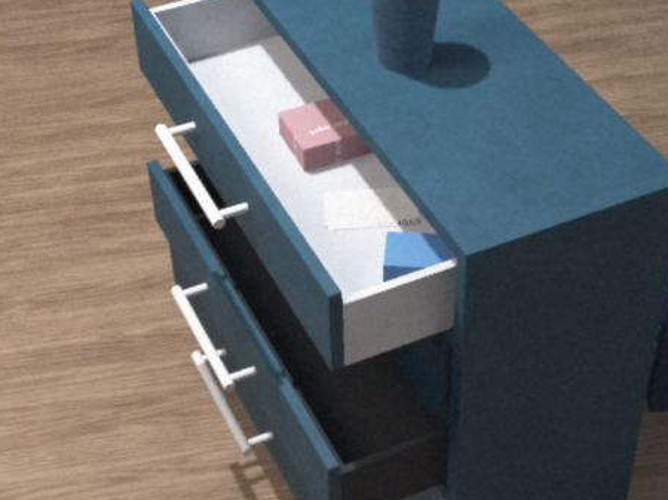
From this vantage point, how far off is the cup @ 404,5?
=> The depth at the cup @ 404,5 is 1210 mm.
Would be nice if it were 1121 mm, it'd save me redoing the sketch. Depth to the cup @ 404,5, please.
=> The z-distance from the camera to the cup @ 404,5 is 1210 mm.
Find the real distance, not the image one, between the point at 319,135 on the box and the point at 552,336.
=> Going straight from the point at 319,135 on the box to the point at 552,336 covers 301 mm.
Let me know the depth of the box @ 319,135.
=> The distance from the camera to the box @ 319,135 is 1320 mm.
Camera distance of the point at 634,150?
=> The z-distance from the camera to the point at 634,150 is 1173 mm.
